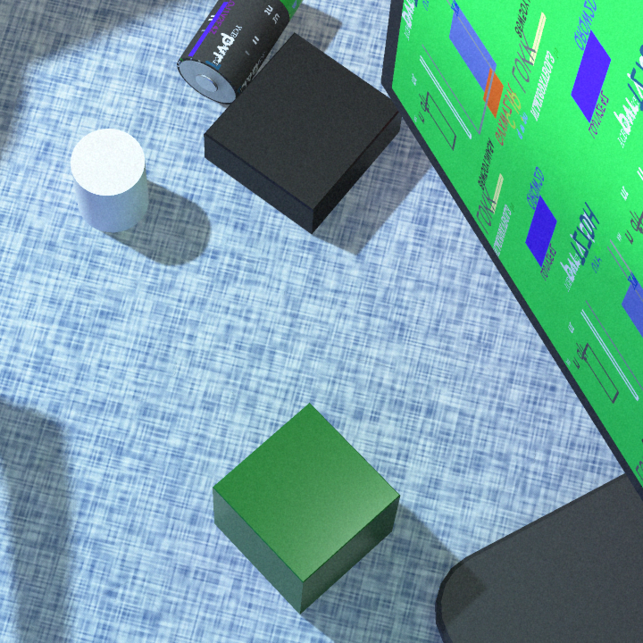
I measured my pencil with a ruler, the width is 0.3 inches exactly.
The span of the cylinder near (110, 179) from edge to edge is 1.2 inches.
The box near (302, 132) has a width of 2.6 inches.
